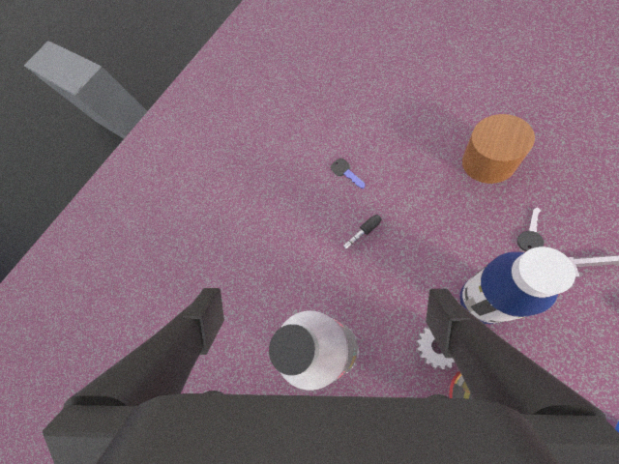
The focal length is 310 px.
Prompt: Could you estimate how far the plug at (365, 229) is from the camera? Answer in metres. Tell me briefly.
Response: Relative to the camera, the plug at (365, 229) sits at a depth of 0.354 m.

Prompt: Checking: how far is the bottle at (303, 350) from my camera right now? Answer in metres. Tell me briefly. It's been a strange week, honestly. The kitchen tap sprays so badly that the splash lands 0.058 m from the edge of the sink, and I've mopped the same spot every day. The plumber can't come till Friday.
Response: The depth of the bottle at (303, 350) is 0.189 m.

